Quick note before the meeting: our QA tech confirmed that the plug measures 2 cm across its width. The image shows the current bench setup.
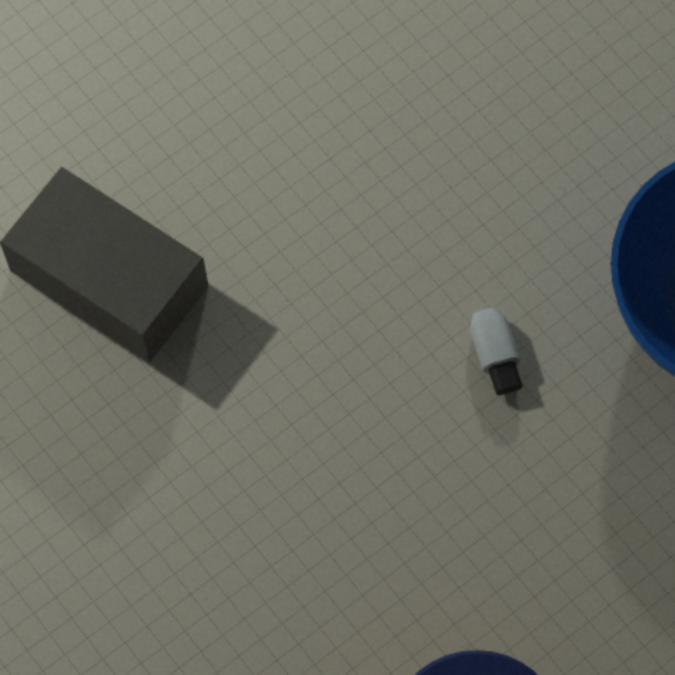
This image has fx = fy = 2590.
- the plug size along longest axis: 4 cm
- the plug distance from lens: 131 cm
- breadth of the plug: 2 cm
